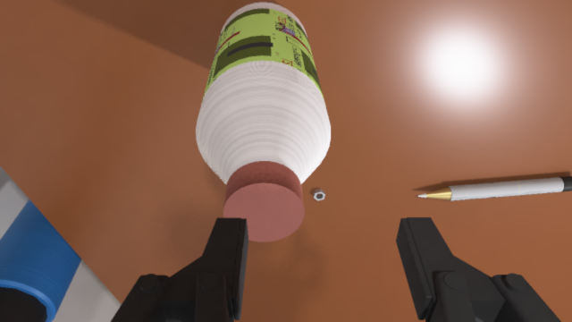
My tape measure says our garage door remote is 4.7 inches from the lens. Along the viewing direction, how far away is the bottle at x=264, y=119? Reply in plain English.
6.3 inches, roughly.
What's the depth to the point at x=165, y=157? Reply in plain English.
Depth: 13.1 inches.
